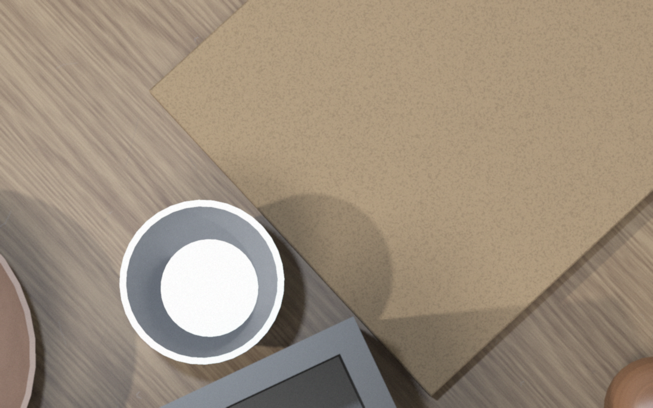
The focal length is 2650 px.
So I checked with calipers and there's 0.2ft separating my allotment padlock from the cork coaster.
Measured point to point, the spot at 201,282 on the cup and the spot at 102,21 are 0.5ft apart.
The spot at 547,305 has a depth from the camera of 4.8ft.
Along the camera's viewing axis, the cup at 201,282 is 4.8ft out.
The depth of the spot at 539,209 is 4.7ft.
